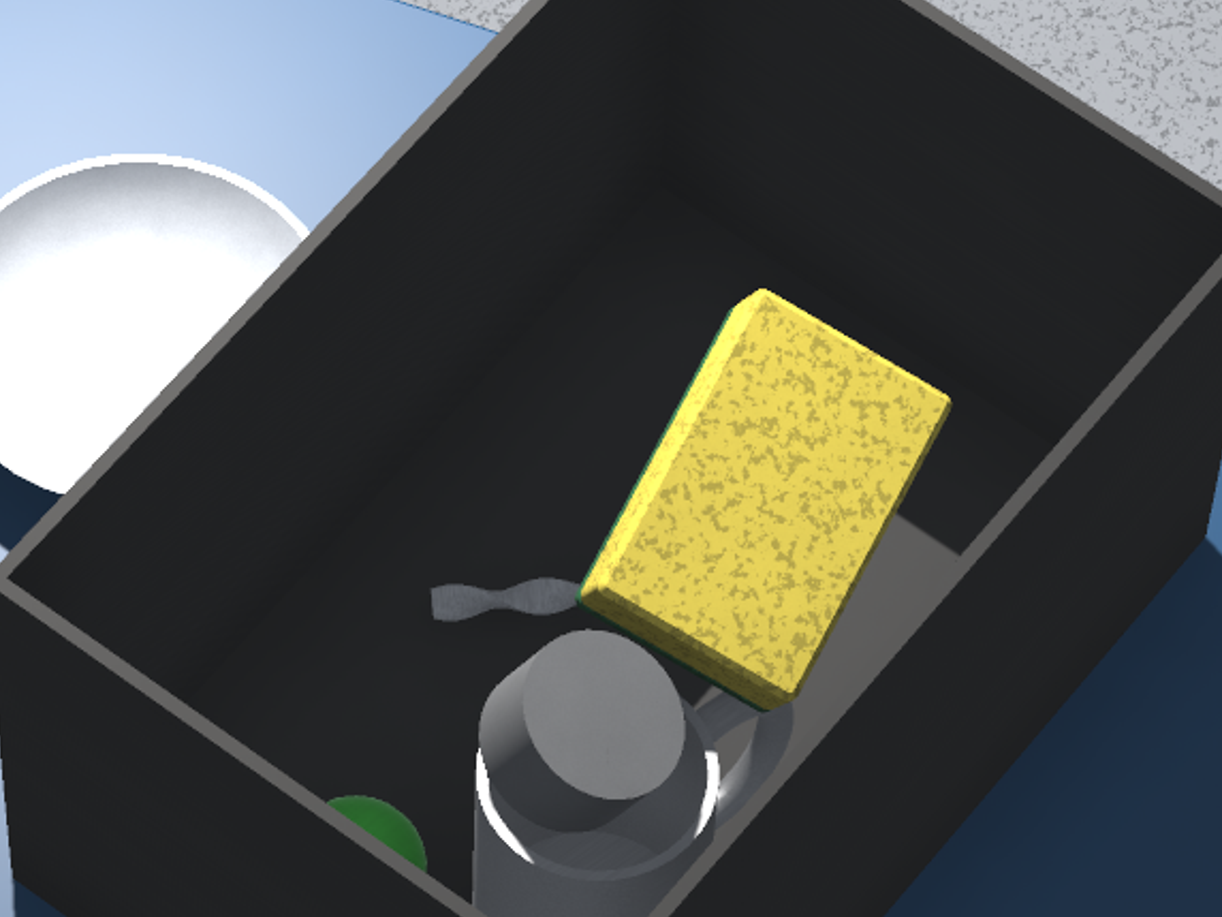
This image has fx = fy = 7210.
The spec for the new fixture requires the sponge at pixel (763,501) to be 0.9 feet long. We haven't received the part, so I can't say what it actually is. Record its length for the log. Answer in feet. 0.3
